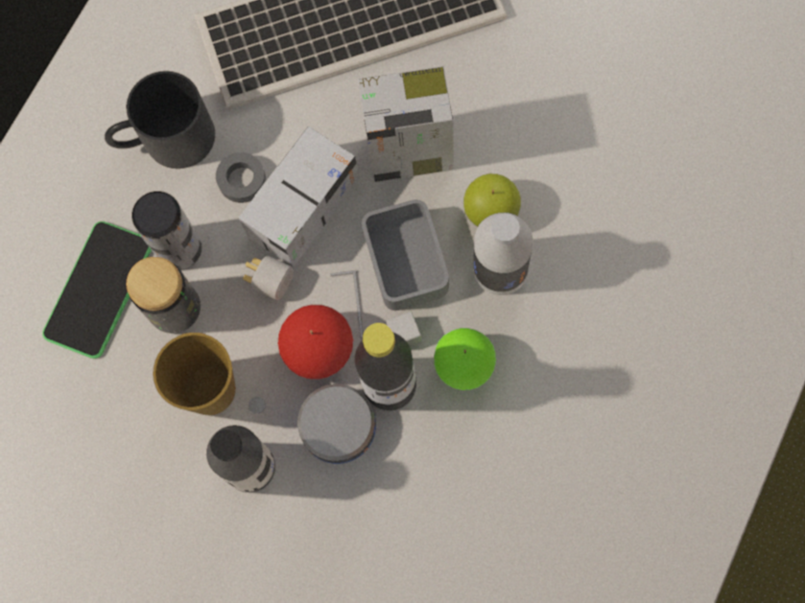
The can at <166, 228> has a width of 5 cm.
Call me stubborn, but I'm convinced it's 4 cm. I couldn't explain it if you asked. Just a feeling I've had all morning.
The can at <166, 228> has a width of 5 cm.
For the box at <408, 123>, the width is 9 cm.
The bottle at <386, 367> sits 135 cm from the camera.
